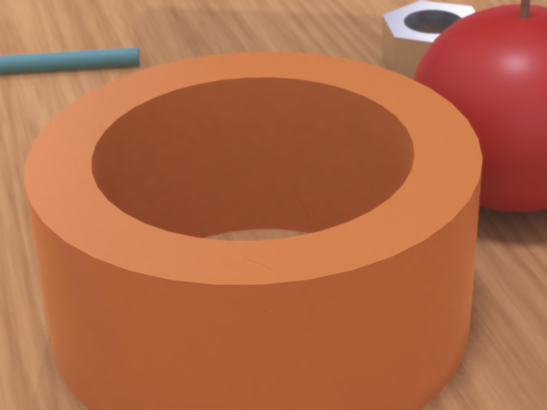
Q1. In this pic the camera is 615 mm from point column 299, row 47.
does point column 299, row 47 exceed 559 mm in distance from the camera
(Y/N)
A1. Y

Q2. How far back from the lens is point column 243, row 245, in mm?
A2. 349

